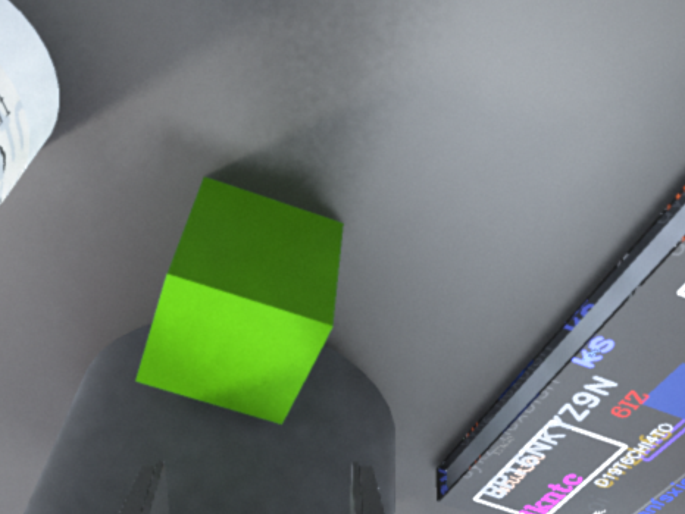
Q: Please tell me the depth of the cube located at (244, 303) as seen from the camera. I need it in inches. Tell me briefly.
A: It's 5 inches away.
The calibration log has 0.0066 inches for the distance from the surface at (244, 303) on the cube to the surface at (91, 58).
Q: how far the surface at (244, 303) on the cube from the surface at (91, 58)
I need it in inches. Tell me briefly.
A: About 2 inches, going by the photo. Is 0.0066 inches a typo?
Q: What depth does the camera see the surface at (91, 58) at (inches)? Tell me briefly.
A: 5 inches from the camera.
